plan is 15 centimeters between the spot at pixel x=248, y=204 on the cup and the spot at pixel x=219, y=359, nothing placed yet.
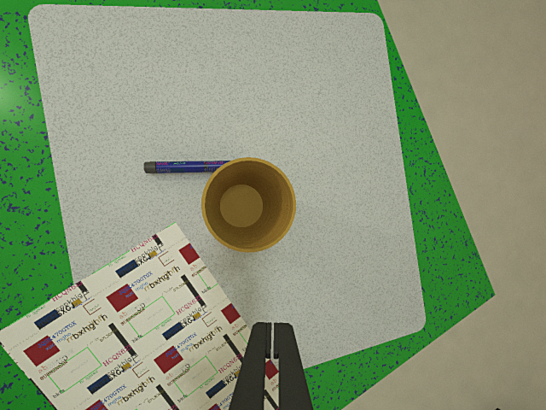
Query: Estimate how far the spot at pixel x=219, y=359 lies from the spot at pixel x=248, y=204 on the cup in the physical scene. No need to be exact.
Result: 19 centimeters
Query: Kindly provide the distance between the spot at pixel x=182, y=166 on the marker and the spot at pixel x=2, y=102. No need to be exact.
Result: 19 centimeters
